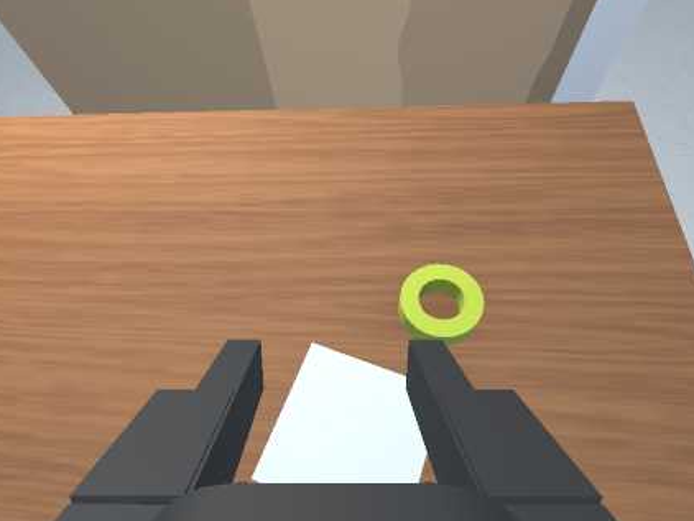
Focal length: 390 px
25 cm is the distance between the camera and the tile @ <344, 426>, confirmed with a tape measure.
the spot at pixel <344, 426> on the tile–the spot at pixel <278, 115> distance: 32 cm
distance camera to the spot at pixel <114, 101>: 67 cm
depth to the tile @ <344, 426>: 25 cm
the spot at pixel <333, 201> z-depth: 36 cm
